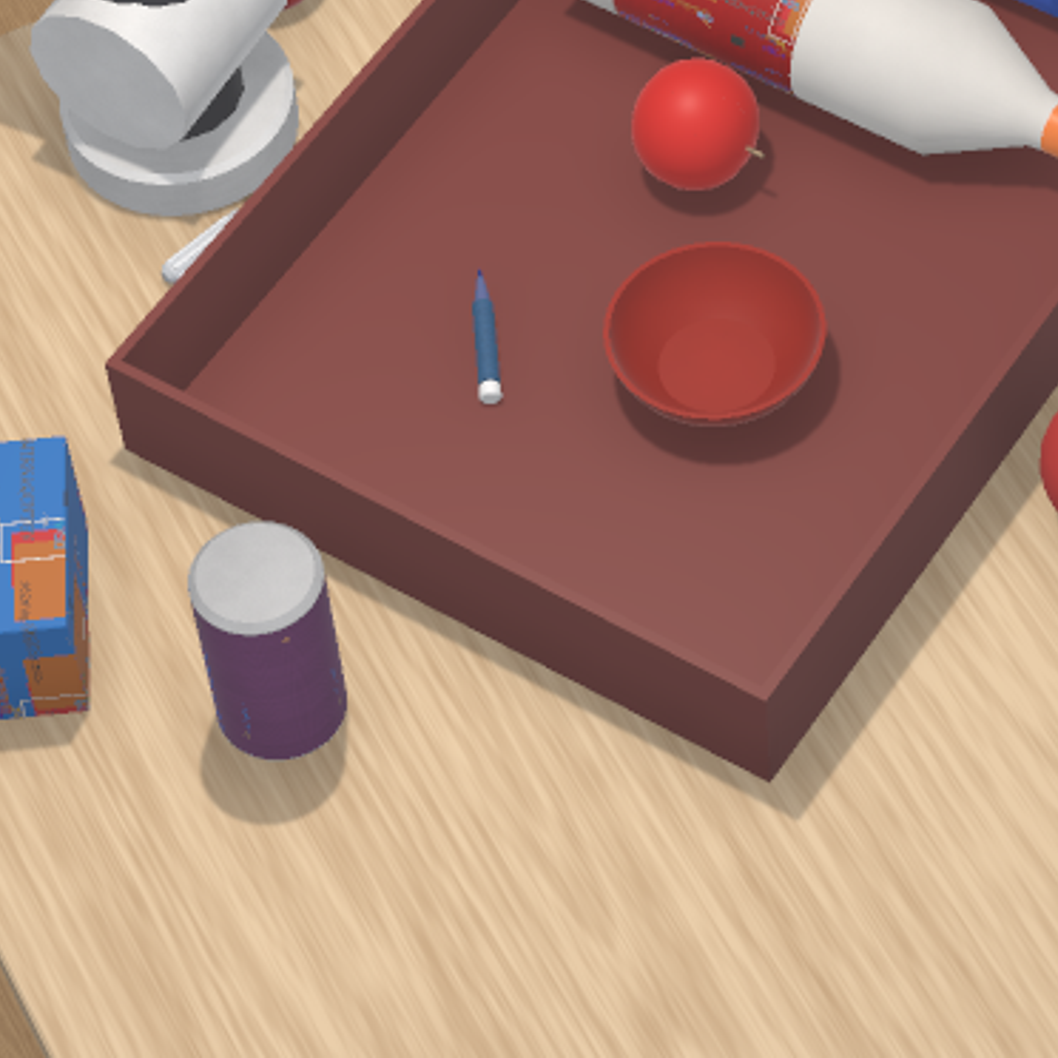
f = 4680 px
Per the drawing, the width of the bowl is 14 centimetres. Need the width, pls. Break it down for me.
Real size ~ 14.0 cm (given)
So the width is 14.0 cm.
